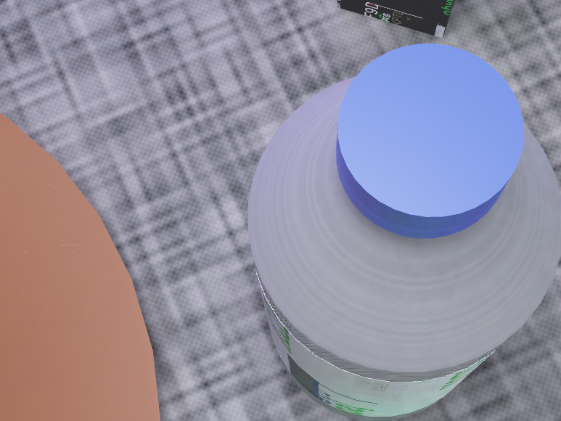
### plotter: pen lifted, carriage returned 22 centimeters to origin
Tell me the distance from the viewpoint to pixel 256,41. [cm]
34.5 centimetres

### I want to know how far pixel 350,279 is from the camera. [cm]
18.8 centimetres

